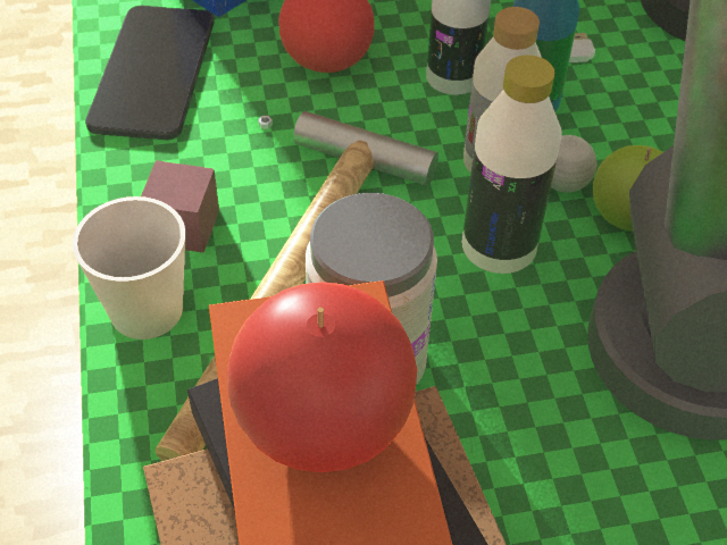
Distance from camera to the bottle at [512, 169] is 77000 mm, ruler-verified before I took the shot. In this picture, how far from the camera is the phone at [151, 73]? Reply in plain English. It's about 878 mm away.
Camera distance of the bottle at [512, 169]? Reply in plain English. That 77000 mm doesn't fit this picture. I'd estimate 680 mm.
